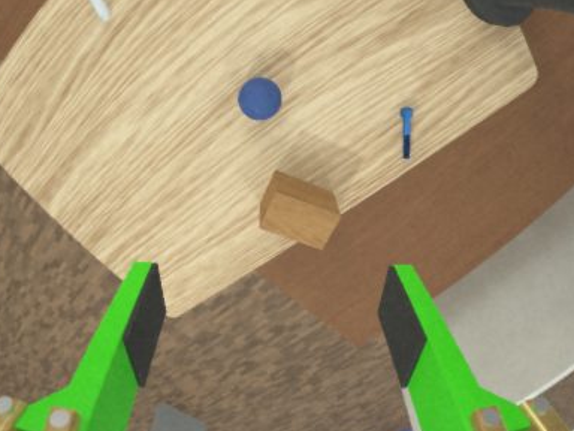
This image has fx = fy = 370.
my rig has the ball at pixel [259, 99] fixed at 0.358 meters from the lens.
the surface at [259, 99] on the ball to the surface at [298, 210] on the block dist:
0.127 meters.
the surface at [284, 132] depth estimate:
0.424 meters.
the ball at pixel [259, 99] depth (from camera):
0.358 meters.
